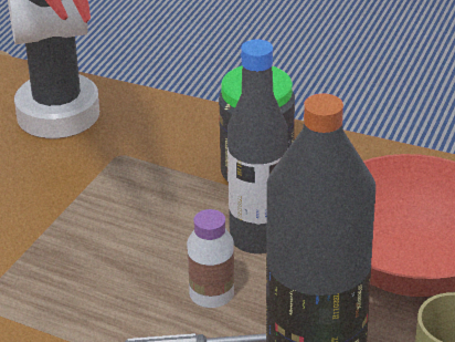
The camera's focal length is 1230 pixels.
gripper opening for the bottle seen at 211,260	44 mm
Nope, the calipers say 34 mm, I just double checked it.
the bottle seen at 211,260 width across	34 mm
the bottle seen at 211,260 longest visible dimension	78 mm
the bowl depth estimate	1007 mm
